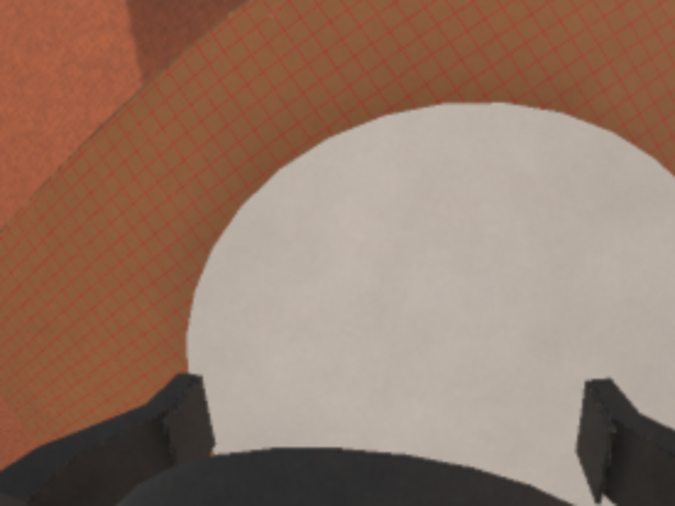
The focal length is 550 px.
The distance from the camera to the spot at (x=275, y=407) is 25.2cm.
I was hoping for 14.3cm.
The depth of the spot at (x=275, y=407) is 25.2cm.
